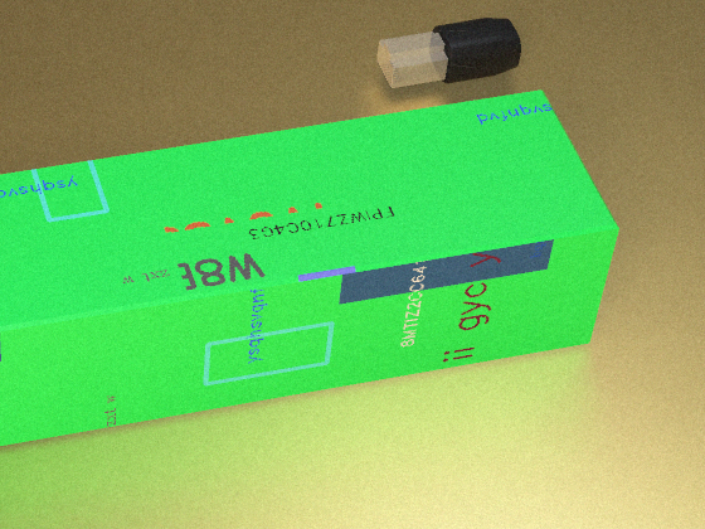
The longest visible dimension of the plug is 3.6 cm.
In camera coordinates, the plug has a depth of 55.1 cm.
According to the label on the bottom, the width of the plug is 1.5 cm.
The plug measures 1.5 cm across.
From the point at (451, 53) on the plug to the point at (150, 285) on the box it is 13.6 cm.
